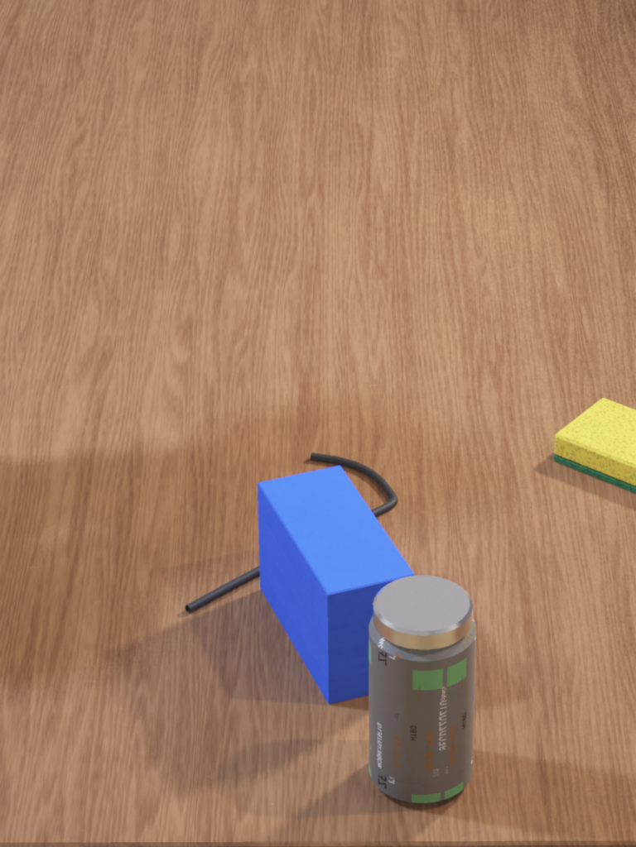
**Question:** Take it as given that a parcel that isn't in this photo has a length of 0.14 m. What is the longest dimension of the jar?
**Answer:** approx. 0.15 m

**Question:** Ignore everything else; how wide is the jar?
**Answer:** approx. 0.07 m

